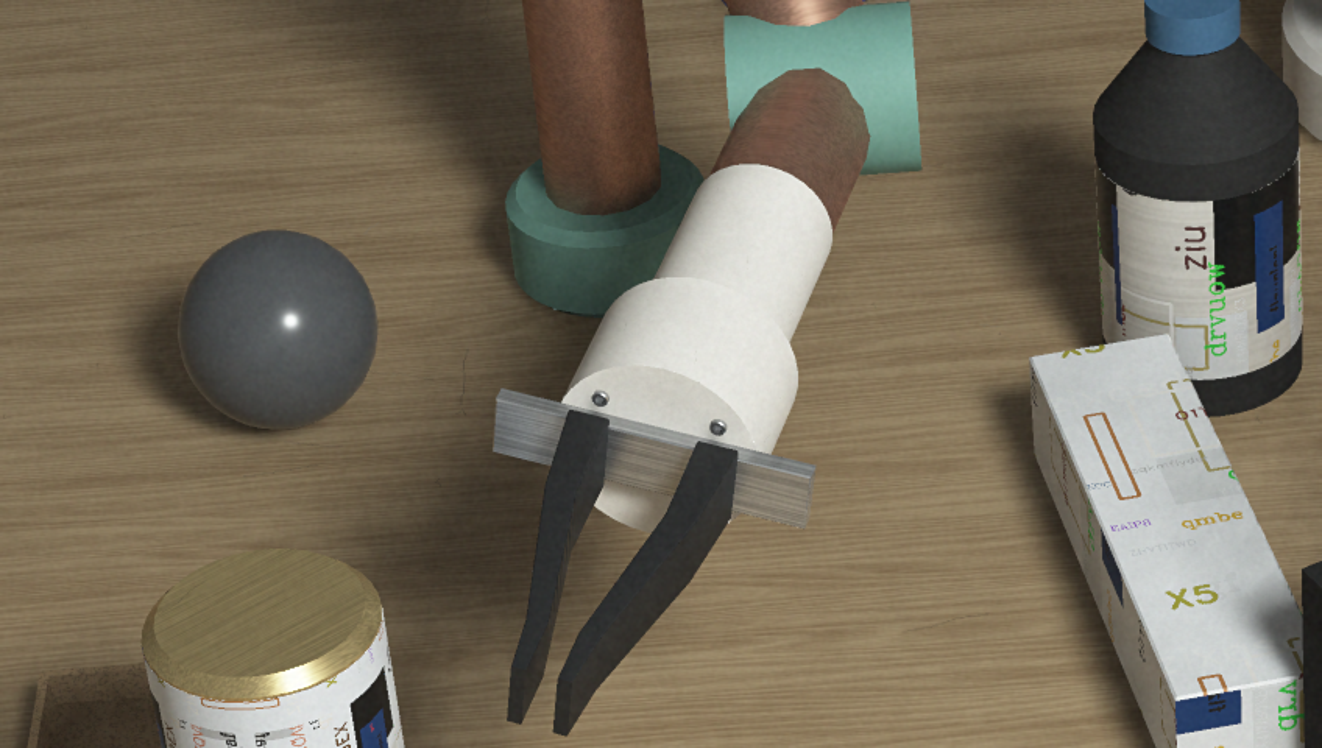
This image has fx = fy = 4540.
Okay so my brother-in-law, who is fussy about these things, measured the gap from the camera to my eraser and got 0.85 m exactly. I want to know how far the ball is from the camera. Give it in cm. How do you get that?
Real size ≈ 6.5 cm
Edges: (189, 374), (366, 285)
Apparent size = sqrt((366 - 189)^2 + (374 - 285)^2) = 198 px
Distance from the camera = focal length * real size / apparent size = 4540 * 6.5 / 198 = 149.0 cm
